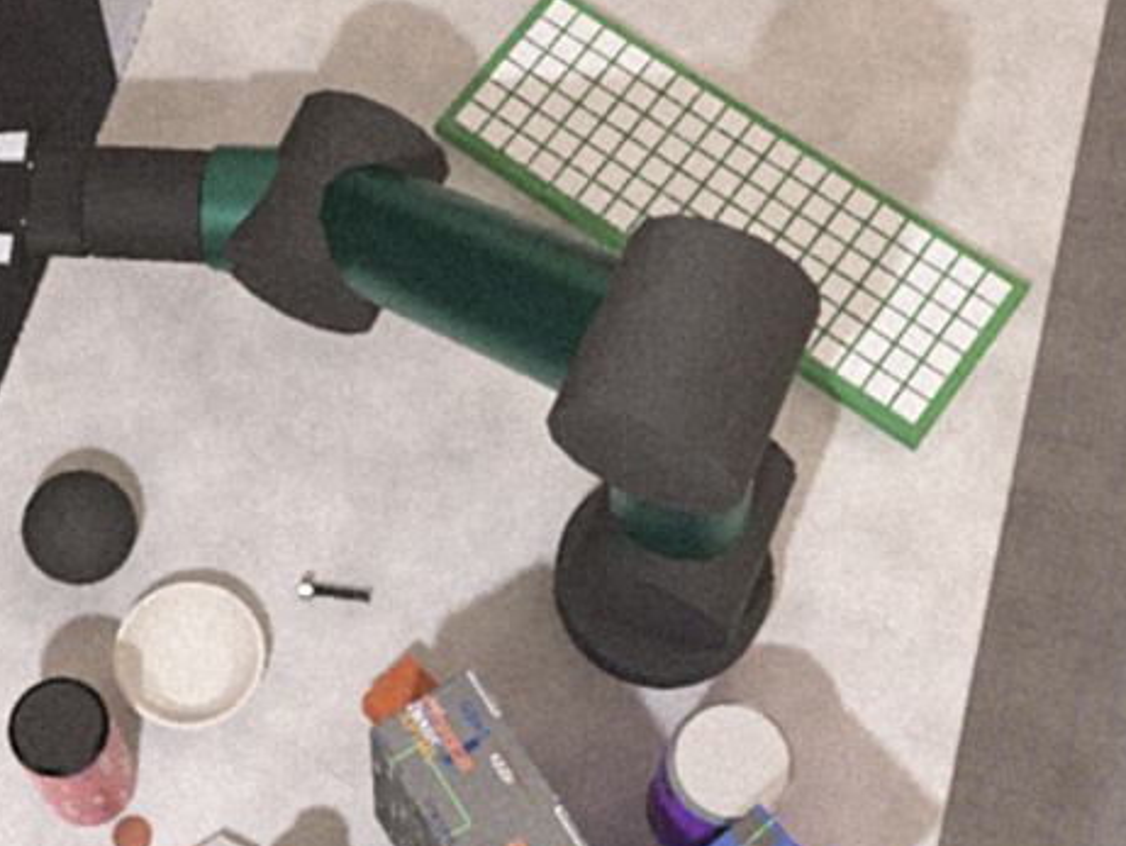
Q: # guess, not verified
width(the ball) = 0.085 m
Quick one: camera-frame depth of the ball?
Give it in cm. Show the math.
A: Real size ≈ 6.3 cm
Opposite edges: (23, 527), (135, 527)
Size in pixels = 135 − 23 = 112 px
Focal length ≈ 2300 px
Distance from the camera = focal length × real size / size in pixels = 2300 × 6.3 / 112 = 129.4 cm
